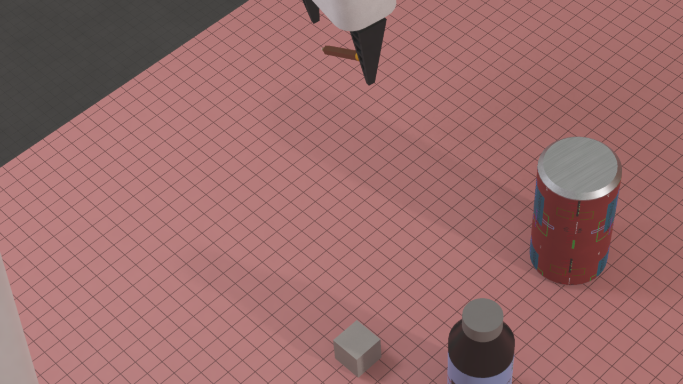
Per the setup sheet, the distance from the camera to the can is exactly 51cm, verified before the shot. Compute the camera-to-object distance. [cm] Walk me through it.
Distance from the camera ≈ 51.0 cm, as given
There's nothing to calculate: the depth is 51.0 cm.
